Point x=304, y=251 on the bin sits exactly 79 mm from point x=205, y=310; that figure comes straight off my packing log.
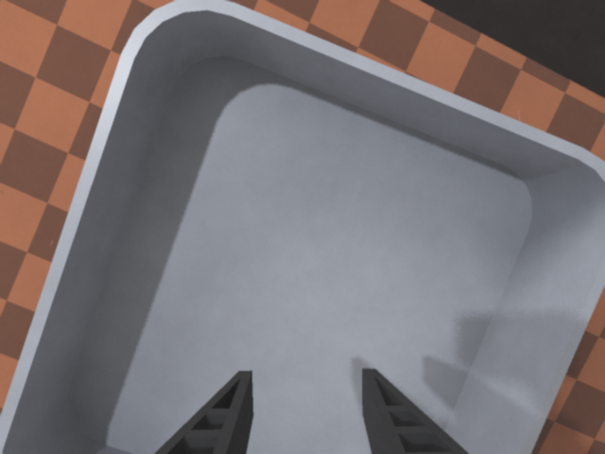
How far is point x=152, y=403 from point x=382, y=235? approx. 197 mm
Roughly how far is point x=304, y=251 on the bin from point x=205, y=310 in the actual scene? 79 mm
